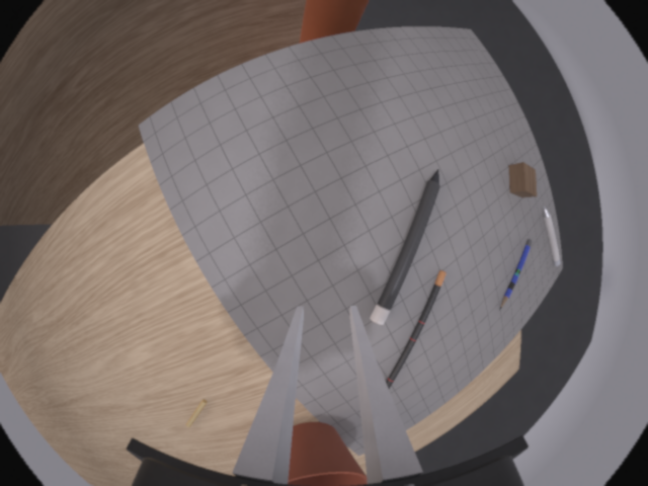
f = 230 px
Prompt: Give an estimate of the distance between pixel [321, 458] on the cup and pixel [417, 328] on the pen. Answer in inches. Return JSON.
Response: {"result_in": 5.9}

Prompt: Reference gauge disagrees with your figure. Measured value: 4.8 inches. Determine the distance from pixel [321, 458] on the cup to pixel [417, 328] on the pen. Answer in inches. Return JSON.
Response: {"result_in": 4.8}

